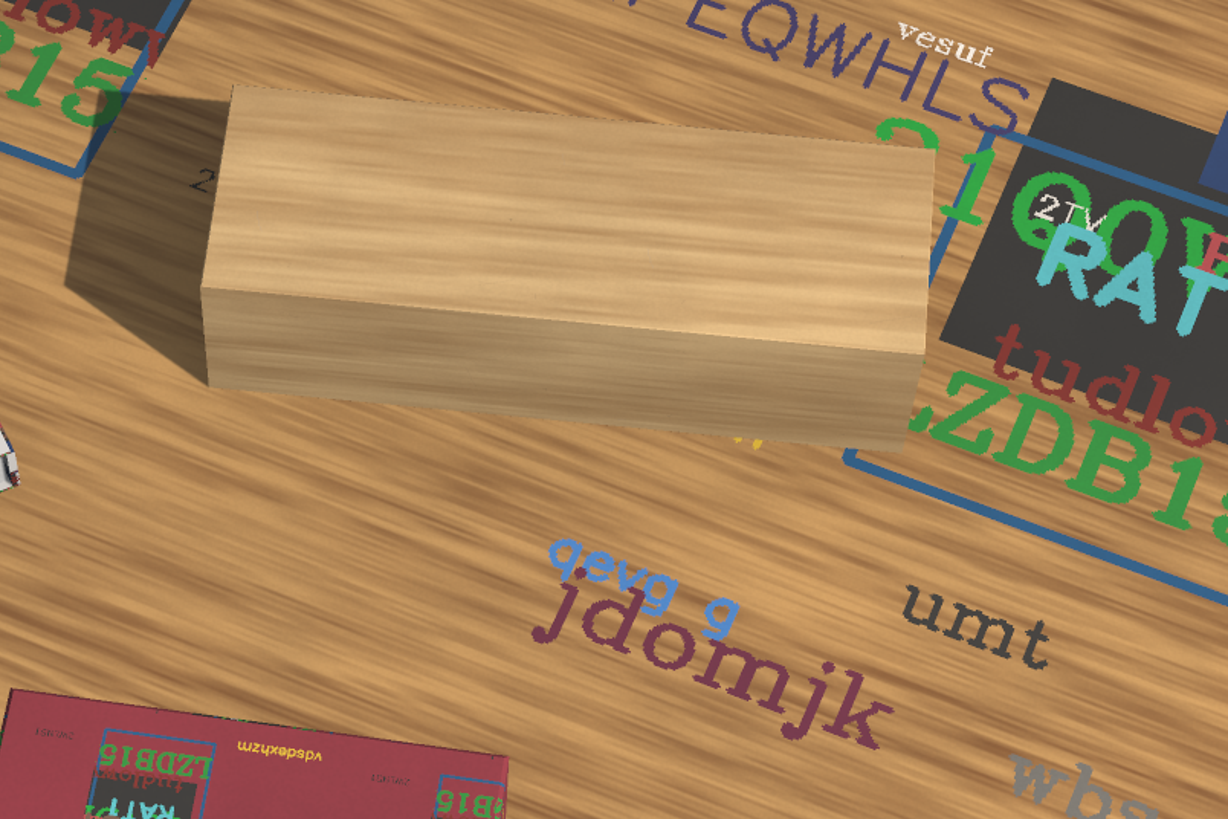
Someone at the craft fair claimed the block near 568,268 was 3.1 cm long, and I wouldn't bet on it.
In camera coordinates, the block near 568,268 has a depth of 86.3 cm.
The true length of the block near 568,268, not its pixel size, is 16.6 cm.
